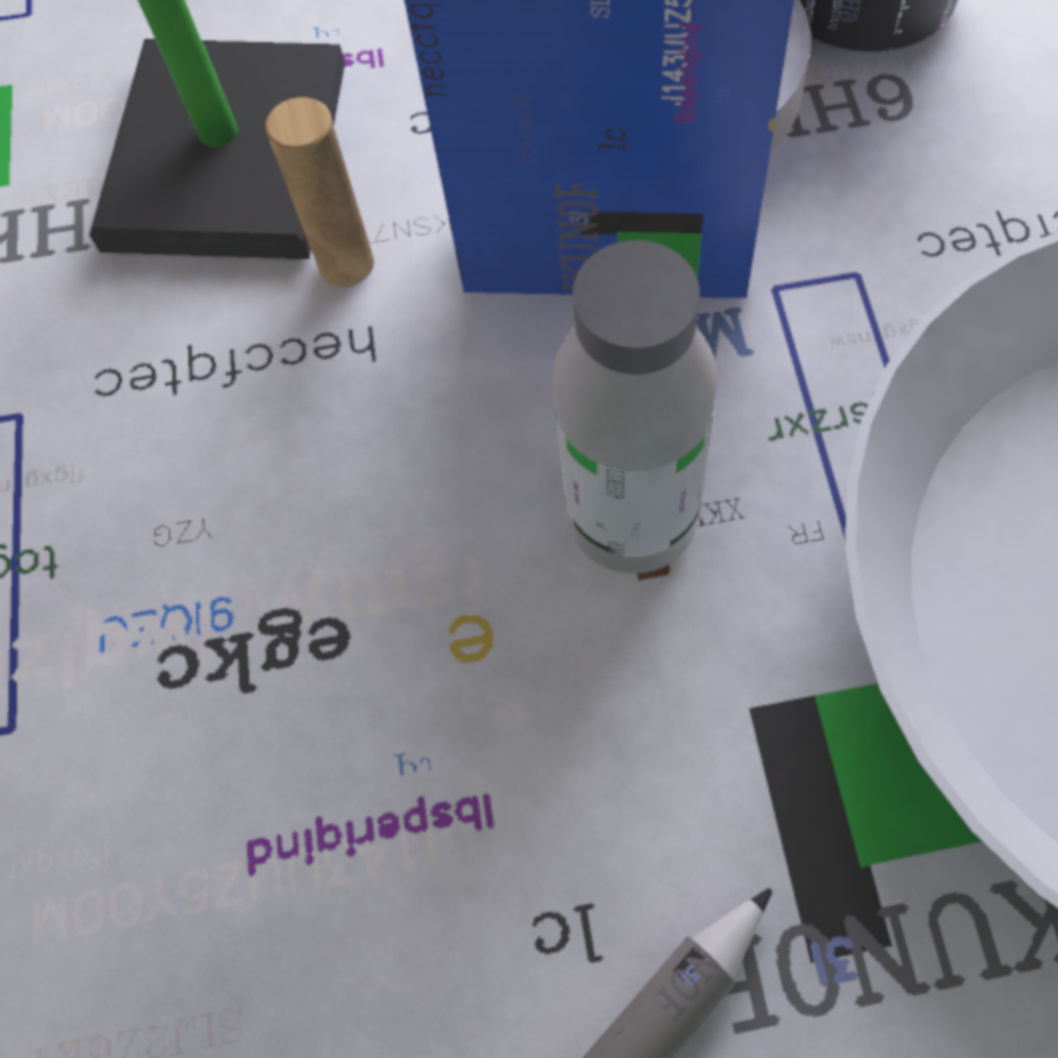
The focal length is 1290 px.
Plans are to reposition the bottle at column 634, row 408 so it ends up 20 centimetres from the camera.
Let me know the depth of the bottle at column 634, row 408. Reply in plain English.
The distance from the camera to the bottle at column 634, row 408 is 32 centimetres.
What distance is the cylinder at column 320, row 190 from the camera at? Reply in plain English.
Relative to the camera, the cylinder at column 320, row 190 sits at a depth of 41.3 centimetres.
